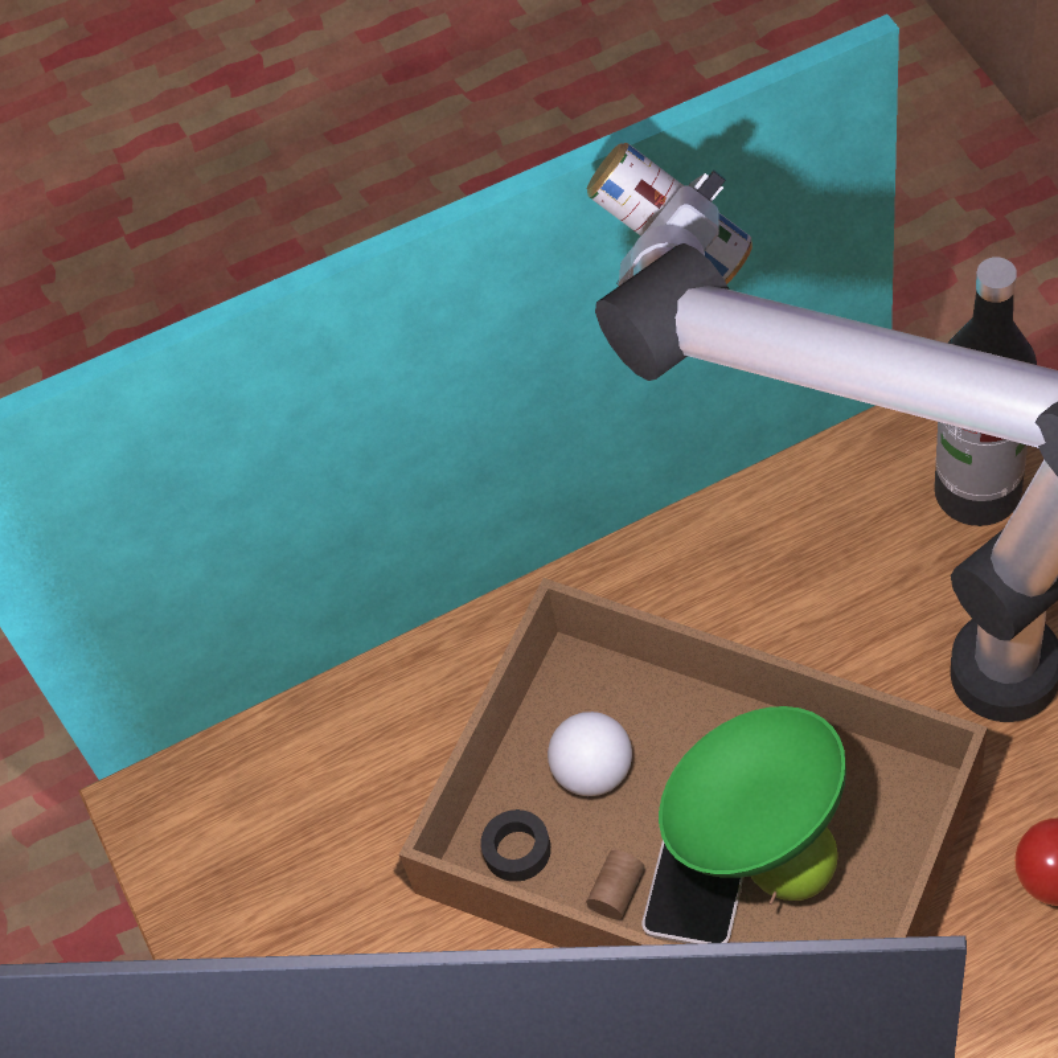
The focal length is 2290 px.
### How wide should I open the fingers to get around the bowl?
about 0.15 m

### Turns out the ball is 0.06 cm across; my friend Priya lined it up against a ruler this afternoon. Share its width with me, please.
I think there's been a mix-up: it looks like 0.06 m, not 0.06 cm.

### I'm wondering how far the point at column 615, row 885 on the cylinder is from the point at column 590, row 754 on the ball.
about 0.1 m

